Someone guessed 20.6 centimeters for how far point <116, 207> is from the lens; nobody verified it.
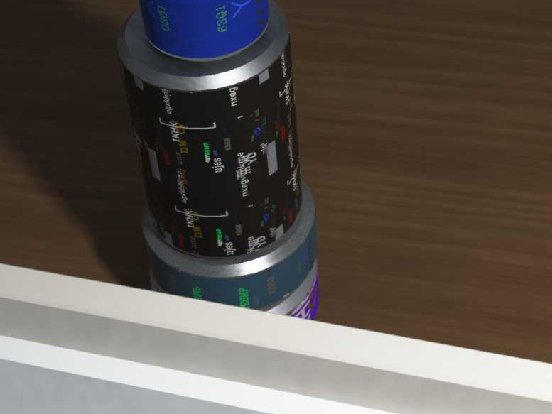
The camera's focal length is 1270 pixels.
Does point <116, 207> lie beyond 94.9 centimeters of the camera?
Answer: No
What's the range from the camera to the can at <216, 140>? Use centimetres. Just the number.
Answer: 53.7
